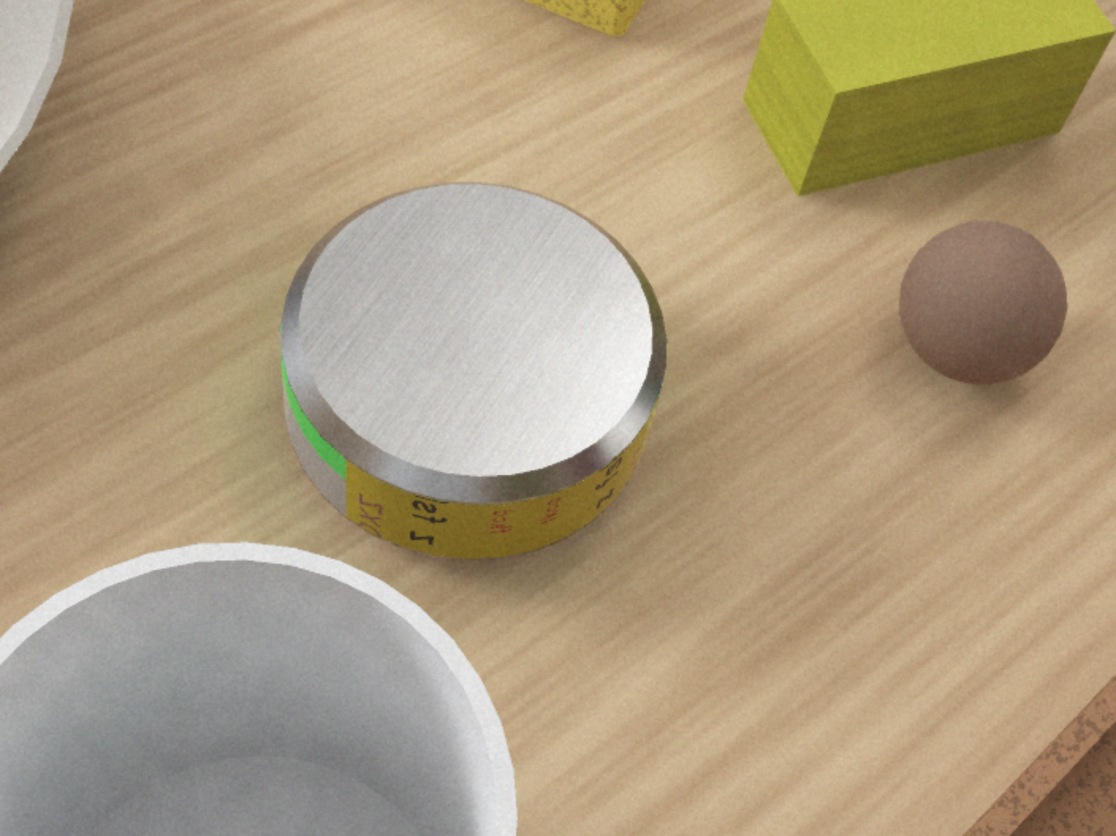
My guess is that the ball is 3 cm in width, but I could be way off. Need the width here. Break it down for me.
Distance from the camera ~ 38.4 cm
Edge pixels: (899, 302), (1066, 302)
Size in the image = 1066 - 899 = 167 px
Focal length ~ 1620 px
Actual size = distance from the camera * size in the image / focal length = 38.4 * 167 / 1620 = 4.0 cm
